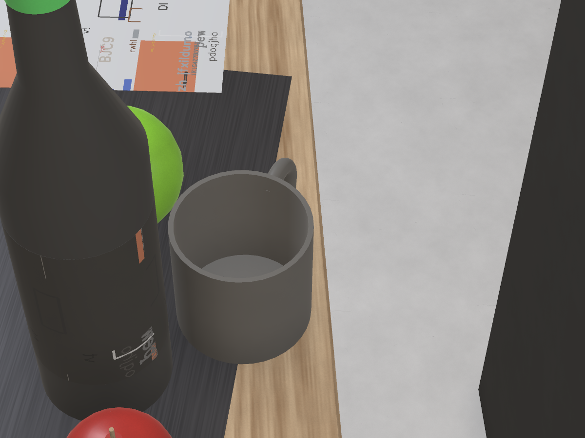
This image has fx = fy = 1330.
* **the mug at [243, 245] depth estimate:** 0.813 m
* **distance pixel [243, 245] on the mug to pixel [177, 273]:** 0.081 m
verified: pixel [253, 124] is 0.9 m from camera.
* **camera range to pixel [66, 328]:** 0.679 m
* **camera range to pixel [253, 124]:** 0.9 m
